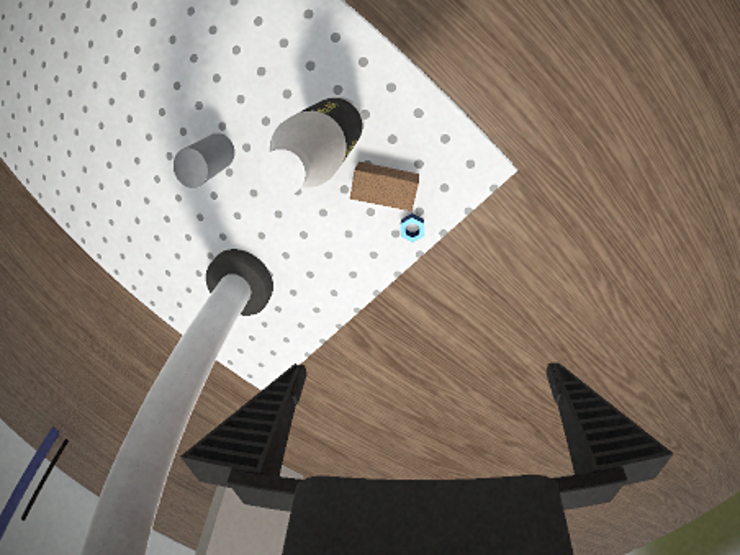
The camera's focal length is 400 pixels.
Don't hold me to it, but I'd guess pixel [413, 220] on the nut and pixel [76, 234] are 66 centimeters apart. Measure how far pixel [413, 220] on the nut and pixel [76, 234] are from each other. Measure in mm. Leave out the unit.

516

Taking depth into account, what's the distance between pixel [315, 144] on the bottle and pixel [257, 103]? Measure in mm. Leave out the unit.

175

